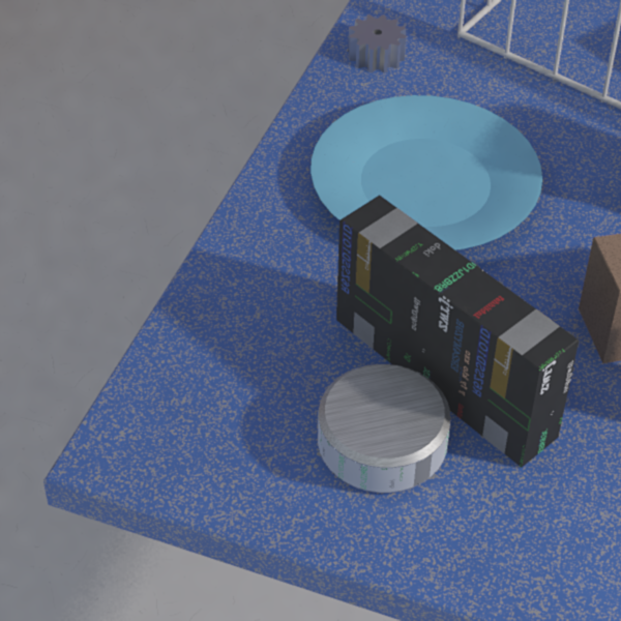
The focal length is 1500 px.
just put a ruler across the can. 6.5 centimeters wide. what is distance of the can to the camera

74.4 centimeters.

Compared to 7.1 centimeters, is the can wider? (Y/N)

N.

